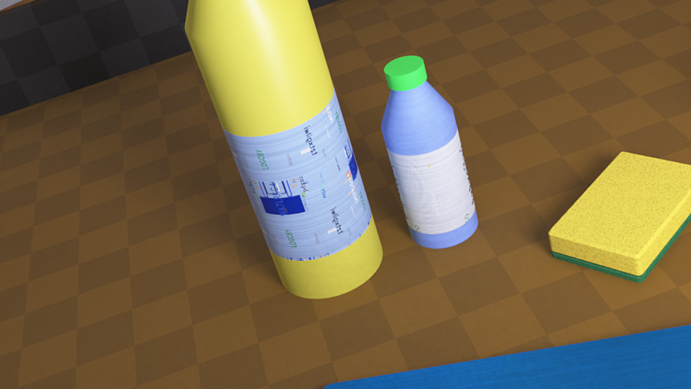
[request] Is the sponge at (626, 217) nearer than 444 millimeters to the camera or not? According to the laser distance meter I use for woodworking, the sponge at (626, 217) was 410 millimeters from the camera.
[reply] yes
